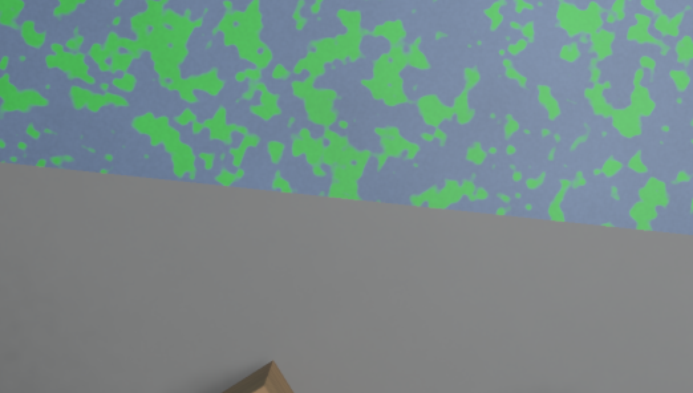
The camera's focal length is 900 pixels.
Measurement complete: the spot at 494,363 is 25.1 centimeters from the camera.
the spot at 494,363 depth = 25.1 centimeters
